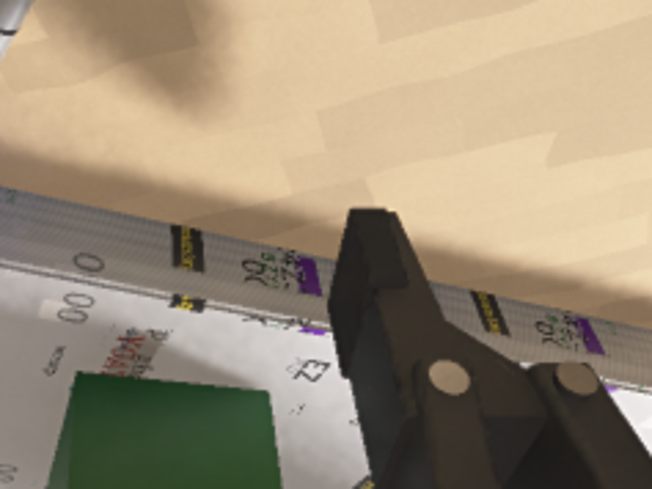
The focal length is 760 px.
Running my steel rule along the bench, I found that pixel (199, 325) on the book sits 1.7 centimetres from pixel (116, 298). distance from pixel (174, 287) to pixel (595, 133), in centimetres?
7.8 centimetres
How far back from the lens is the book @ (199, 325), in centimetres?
13.9 centimetres
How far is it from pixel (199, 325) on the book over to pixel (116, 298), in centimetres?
1.7 centimetres
